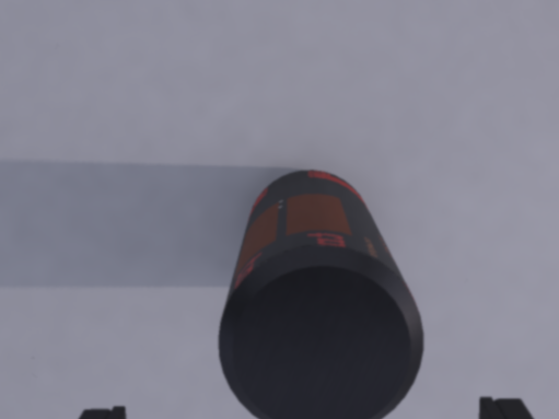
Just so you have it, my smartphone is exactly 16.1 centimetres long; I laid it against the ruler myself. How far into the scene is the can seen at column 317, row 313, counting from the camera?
17.6 centimetres

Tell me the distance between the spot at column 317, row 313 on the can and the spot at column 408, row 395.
16.8 centimetres

